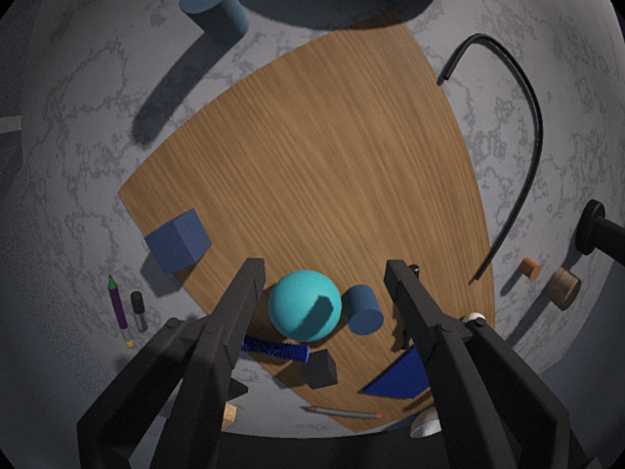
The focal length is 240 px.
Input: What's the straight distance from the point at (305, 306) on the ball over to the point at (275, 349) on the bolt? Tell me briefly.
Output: 3.6 inches or so.
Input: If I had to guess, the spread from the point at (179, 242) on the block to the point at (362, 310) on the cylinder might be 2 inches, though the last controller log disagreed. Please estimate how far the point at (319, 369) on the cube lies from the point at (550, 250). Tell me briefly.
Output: About 13.2 inches, straight-line.
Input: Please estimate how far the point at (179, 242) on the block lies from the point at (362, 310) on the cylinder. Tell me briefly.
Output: Estimated: 5.7 inches.
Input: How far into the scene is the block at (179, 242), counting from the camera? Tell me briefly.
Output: Estimated at 5.9 inches.
